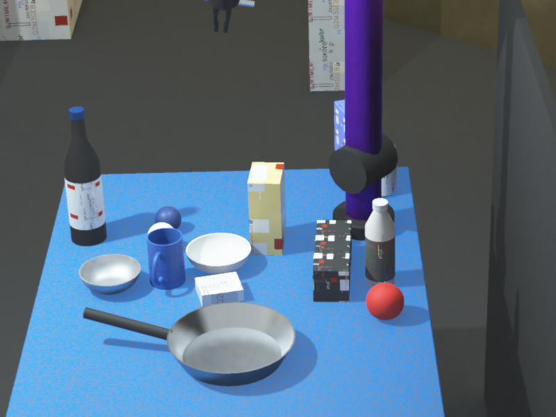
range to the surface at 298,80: 5.7 meters.
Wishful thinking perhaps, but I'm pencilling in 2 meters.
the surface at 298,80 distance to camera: 5.7 meters.
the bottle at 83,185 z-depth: 3.3 meters.
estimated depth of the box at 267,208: 3.3 meters.
